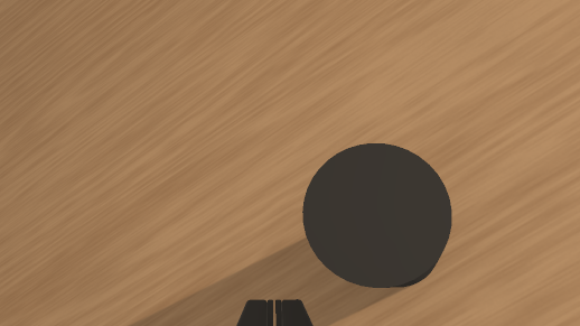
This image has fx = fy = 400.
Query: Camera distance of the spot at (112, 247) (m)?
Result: 0.159
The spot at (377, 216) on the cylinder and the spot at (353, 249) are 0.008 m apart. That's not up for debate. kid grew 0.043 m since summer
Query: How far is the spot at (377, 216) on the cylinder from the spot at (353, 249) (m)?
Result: 0.008
